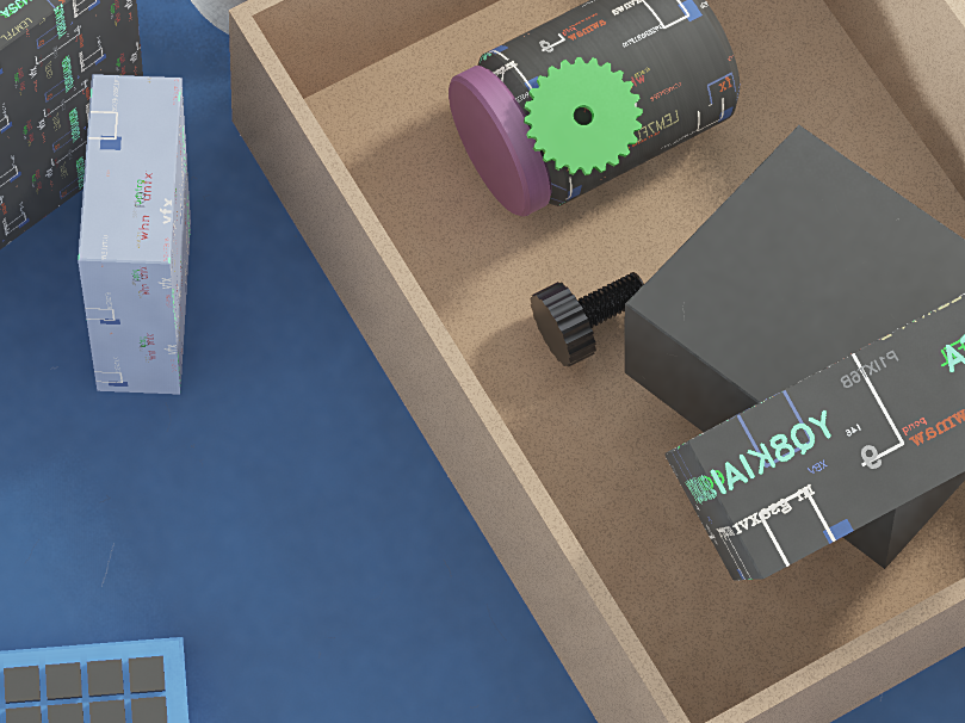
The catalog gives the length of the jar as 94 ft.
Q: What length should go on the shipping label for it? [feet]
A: I think there's been a mix-up: it looks like 0.5 ft, not 94 ft.
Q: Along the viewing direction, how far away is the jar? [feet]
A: 5 ft or so.
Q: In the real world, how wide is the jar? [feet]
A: Something like 0.3 ft.
